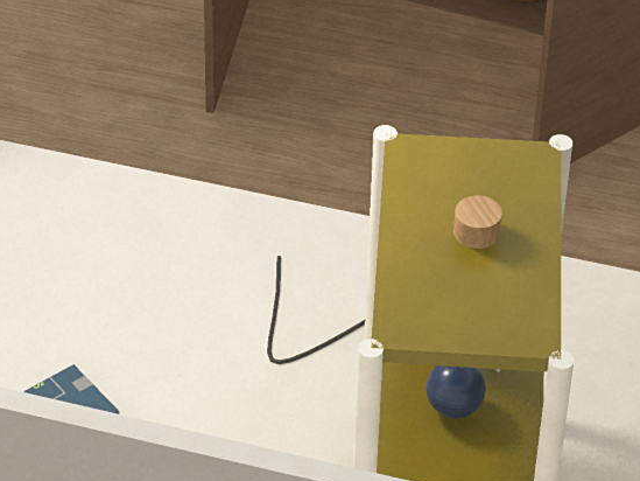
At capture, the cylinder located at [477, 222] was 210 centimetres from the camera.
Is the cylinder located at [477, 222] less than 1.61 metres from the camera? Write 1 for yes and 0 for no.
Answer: 0
